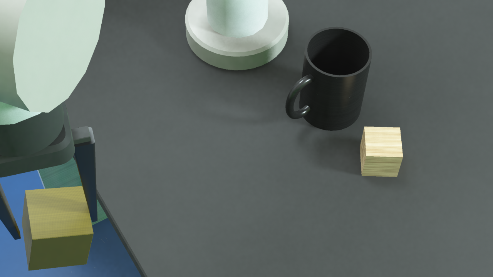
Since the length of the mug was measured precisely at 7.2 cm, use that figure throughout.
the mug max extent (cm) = 7.2
